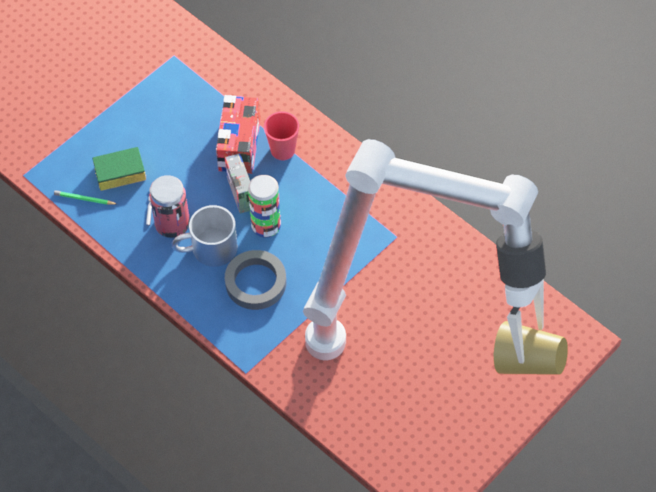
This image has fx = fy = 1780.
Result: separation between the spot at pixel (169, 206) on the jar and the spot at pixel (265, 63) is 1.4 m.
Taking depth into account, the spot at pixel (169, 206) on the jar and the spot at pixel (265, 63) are 1.4 m apart.
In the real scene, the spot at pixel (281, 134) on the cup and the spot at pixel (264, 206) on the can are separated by 0.2 m, point to point.
